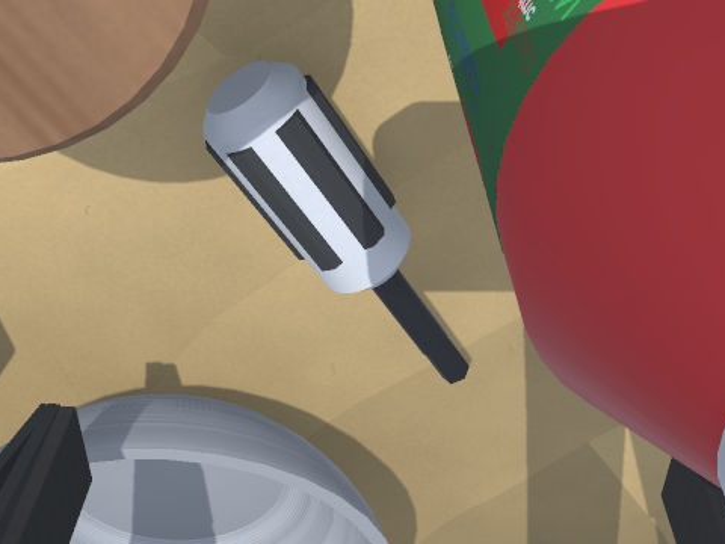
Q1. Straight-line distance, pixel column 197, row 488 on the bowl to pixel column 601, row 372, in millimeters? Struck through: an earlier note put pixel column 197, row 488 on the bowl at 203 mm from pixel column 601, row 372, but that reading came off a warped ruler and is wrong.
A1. approximately 151 mm

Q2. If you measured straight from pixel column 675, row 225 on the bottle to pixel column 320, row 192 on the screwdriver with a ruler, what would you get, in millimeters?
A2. approximately 80 mm

